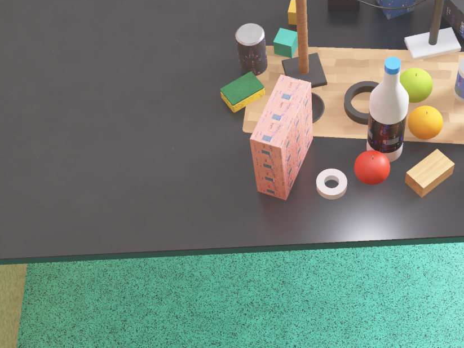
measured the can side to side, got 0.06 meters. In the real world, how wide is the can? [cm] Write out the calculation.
Actual size ≈ 6.0 cm (from the question)
No estimate is needed, so the answer is 6.0 cm.
